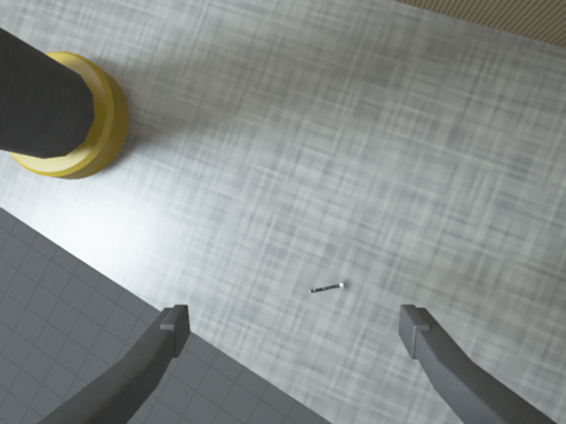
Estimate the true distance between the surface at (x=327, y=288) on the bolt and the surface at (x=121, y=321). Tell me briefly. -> Close to 15.1 centimetres.
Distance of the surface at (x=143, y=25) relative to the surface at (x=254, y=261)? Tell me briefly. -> Approximately 19.4 centimetres.
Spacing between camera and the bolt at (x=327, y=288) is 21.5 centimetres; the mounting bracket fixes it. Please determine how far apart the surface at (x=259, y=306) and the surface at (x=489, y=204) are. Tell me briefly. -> 16.4 centimetres
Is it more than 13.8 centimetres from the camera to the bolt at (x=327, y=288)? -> Yes
